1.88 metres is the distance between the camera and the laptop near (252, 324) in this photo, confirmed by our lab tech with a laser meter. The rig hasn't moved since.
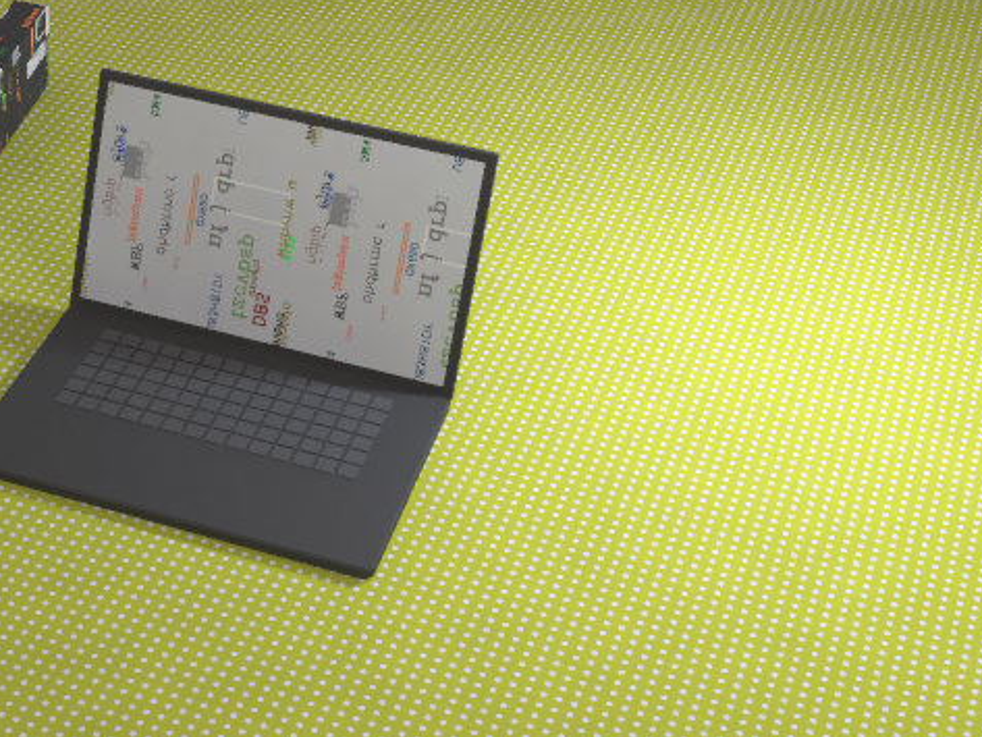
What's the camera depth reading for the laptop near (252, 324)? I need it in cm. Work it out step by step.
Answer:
Distance from the camera = 188.0 cm (from the question)
There's nothing to calculate: the depth is 188.0 cm.
